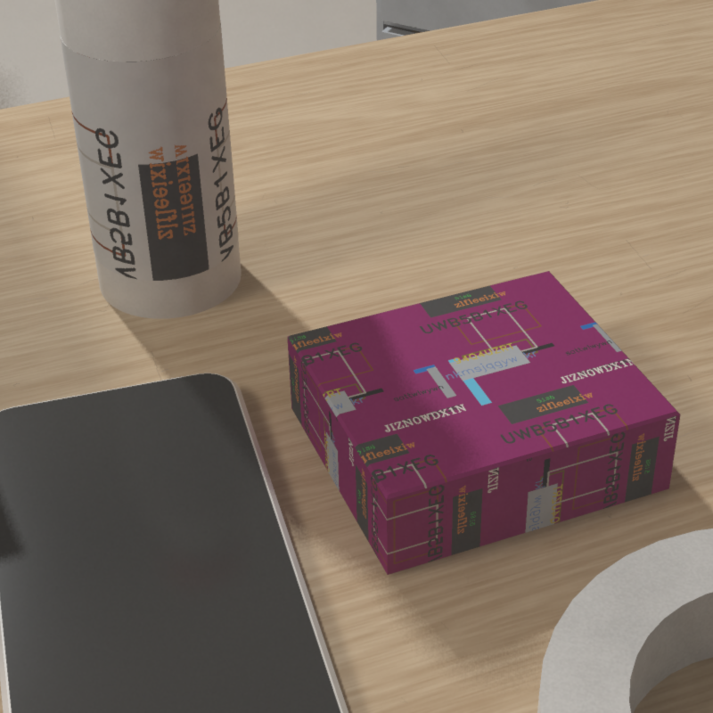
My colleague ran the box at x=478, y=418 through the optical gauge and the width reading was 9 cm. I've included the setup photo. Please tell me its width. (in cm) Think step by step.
Actual span = 9.0 cm (given)
So the width is 9.0 cm.
